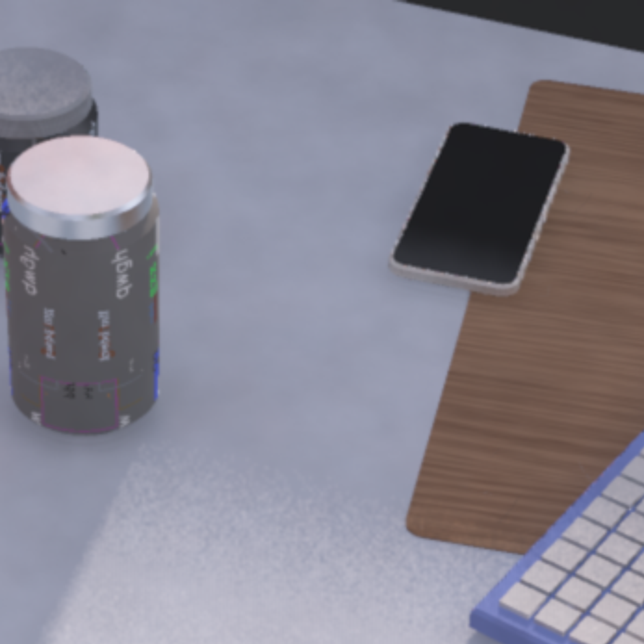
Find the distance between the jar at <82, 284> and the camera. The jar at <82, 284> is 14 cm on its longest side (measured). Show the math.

Actual size = 14.0 cm (as stated)
Opposite edges: (80, 136), (80, 435)
Size in pixels = 435 − 136 = 299 px
Focal length ≈ 2700 px
Distance = focal length × actual size / size in pixels = 2700 × 14.0 / 299 = 126.4 cm
